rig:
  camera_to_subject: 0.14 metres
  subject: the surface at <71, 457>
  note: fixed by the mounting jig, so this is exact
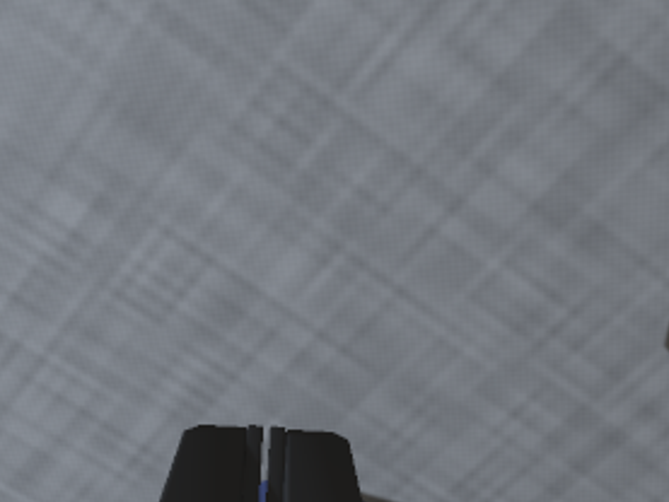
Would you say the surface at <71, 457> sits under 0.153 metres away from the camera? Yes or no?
Yes.

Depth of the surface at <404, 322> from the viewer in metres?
0.129

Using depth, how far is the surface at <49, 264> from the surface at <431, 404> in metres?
0.053

